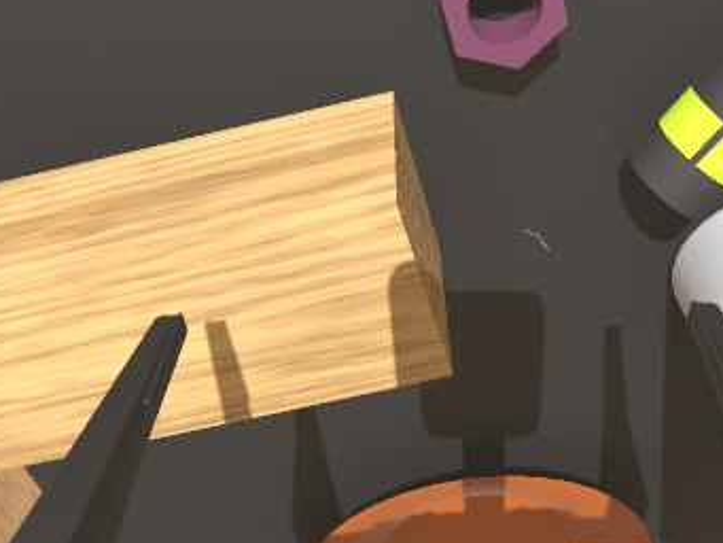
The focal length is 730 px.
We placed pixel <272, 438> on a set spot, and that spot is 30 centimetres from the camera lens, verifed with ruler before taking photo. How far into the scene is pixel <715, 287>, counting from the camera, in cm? 21 centimetres
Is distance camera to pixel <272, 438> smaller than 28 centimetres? No
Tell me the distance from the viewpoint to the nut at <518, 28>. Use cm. 18 centimetres
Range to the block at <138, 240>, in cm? 18 centimetres
